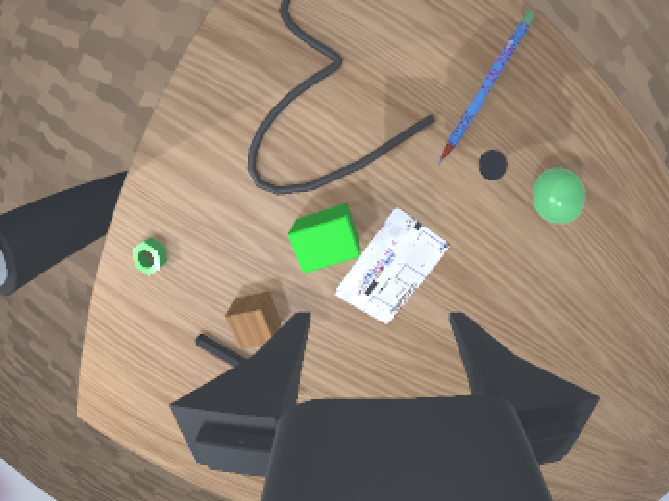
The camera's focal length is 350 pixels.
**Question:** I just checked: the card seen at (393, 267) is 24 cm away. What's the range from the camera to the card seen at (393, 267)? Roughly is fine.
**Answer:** 24 cm

